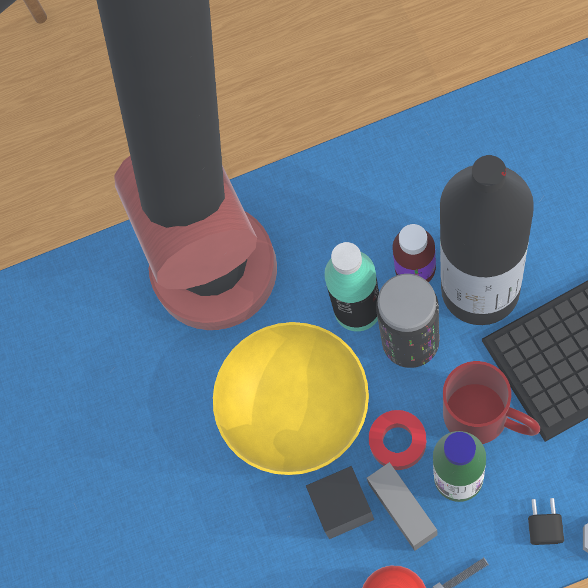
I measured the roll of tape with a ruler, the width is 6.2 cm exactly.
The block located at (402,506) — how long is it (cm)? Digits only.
9

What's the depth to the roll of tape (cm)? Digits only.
134.9

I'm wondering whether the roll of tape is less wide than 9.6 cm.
yes

